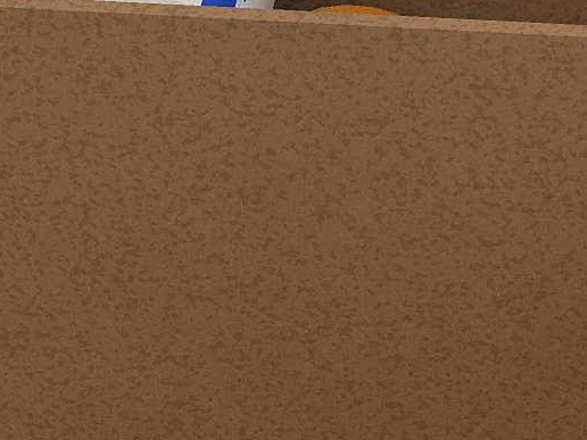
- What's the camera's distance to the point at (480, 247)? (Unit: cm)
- 90.6 centimetres.
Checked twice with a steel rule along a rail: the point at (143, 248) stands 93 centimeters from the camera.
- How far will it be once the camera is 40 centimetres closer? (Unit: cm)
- It works out to 53 centimetres.
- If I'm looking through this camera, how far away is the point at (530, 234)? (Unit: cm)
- It's 90.3 centimetres away.
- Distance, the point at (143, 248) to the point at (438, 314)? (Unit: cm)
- I get 8.6 centimetres.
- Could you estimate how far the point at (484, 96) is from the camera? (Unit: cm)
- The camera is 87.5 centimetres from the point at (484, 96).
